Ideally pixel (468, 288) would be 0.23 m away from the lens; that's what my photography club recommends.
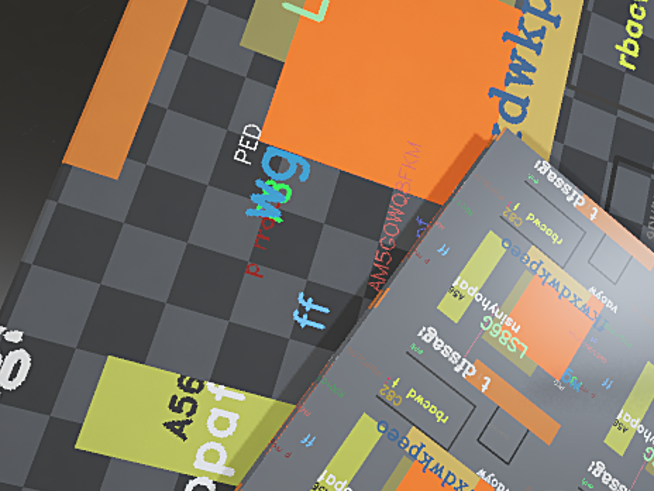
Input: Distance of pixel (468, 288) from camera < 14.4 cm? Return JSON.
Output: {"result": false}
